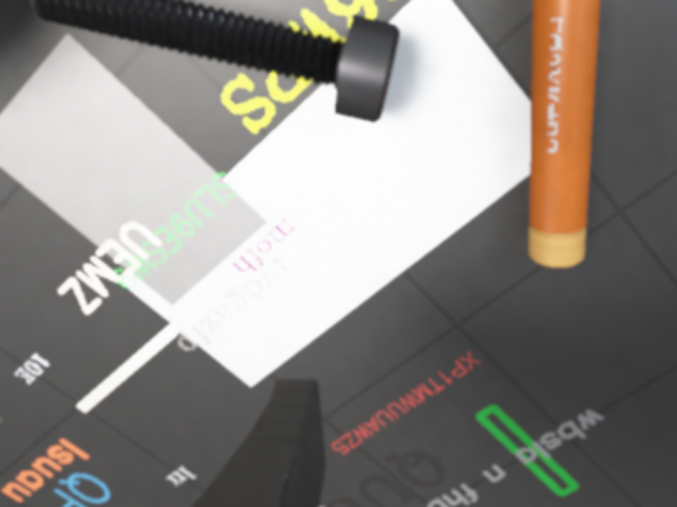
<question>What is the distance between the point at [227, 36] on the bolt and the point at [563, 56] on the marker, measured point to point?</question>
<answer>0.062 m</answer>
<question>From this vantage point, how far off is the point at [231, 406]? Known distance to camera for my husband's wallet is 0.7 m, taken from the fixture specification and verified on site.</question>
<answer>0.151 m</answer>
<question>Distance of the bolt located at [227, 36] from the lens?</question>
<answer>0.09 m</answer>
